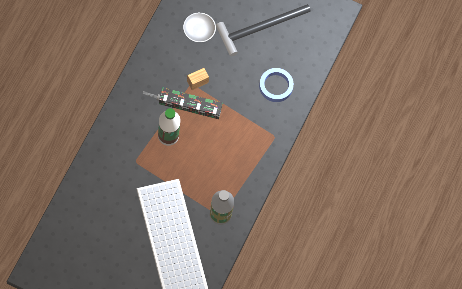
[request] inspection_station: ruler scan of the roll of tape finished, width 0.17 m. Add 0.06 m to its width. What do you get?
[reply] That would be 0.23 m.
